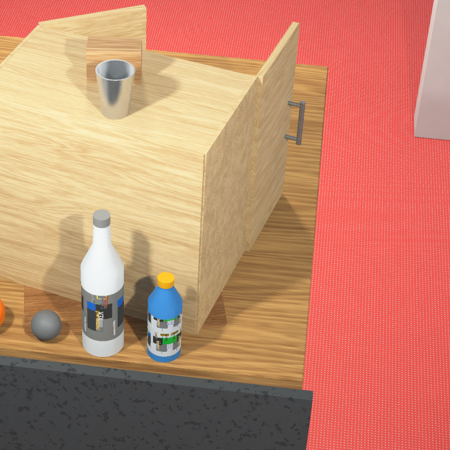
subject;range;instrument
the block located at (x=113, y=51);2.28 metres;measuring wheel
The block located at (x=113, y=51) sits 2.28 metres from the camera.
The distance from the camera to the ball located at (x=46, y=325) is 2.36 metres.
